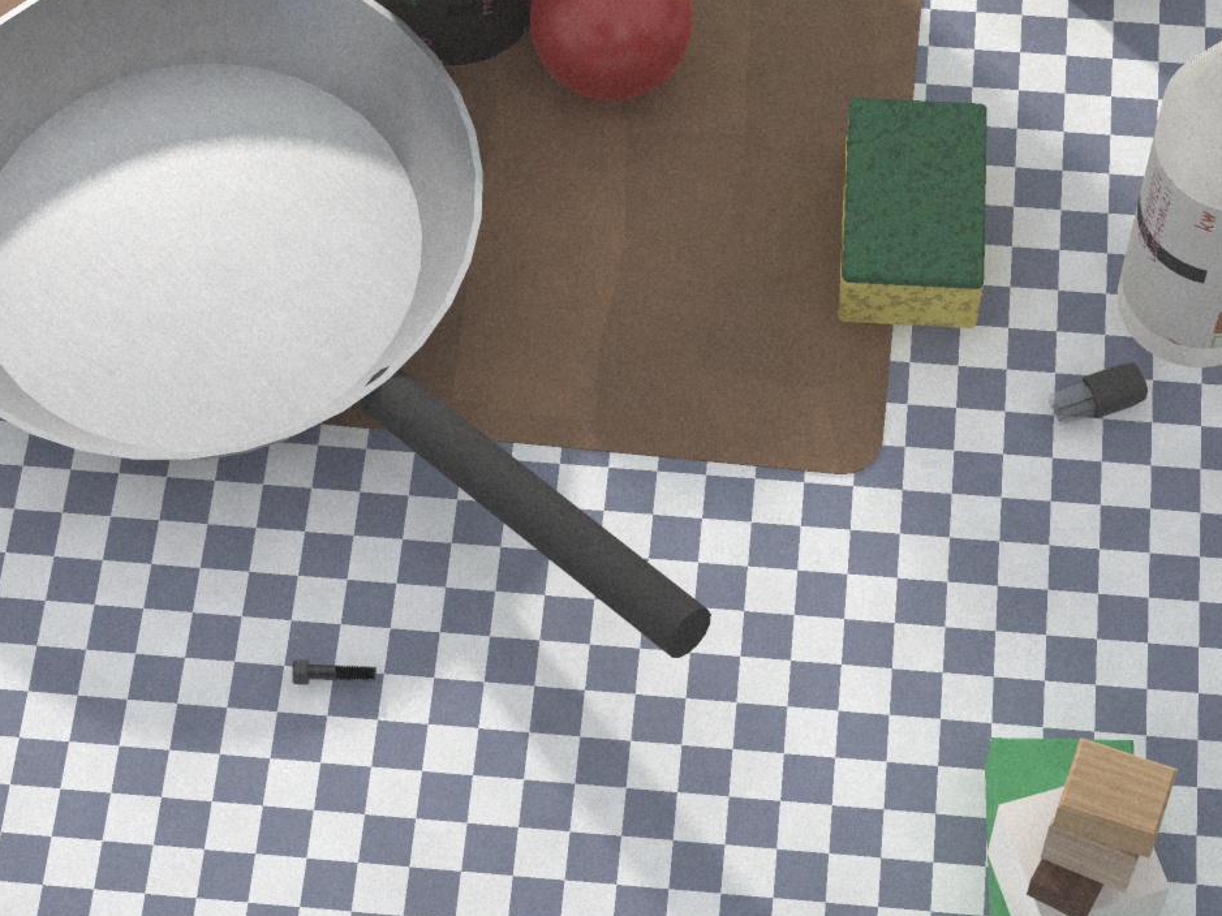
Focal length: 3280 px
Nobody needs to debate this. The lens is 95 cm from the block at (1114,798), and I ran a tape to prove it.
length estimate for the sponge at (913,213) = 8 cm
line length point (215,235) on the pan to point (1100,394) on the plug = 32 cm
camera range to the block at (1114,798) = 95 cm
